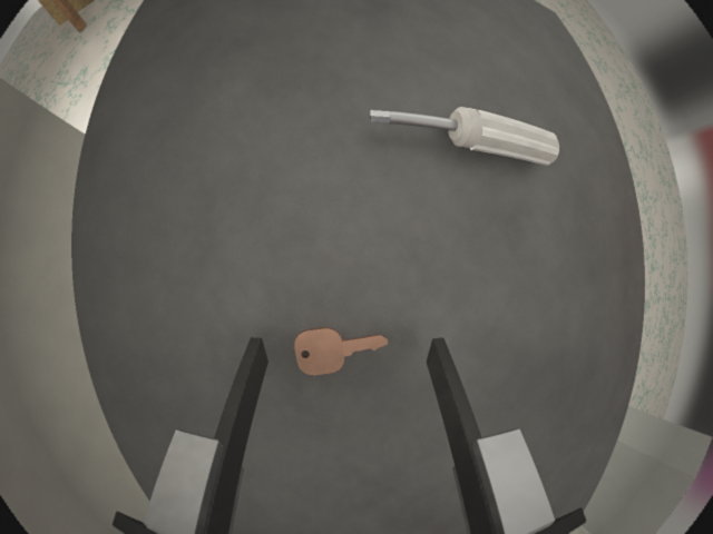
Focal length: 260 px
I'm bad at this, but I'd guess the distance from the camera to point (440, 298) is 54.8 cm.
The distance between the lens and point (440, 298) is 13 cm.
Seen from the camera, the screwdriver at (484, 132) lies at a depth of 11.2 cm.
